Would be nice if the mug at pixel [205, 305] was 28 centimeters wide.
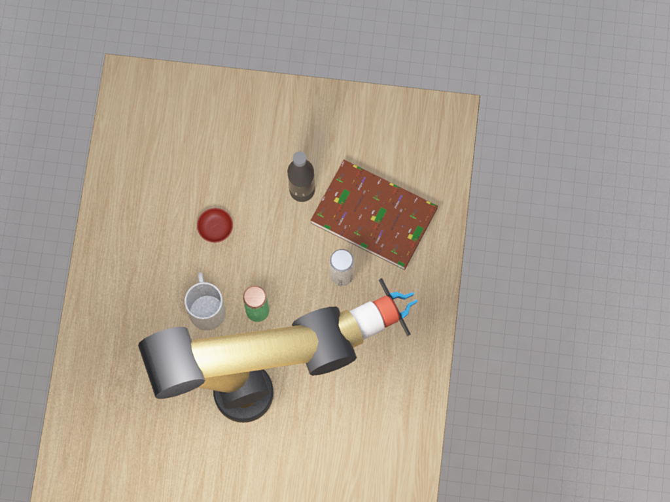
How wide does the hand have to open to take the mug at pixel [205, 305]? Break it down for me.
Distance ≈ 394.4 cm
Opposite edges: (188, 289), (221, 322)
Span in pixels = √((221 − 188)² + (322 − 289)²) = 47 px
Focal length ≈ 1760 px
True span = distance × span in pixels ÷ focal length = 394.4 × 47 ÷ 1760 = 10.5 cm
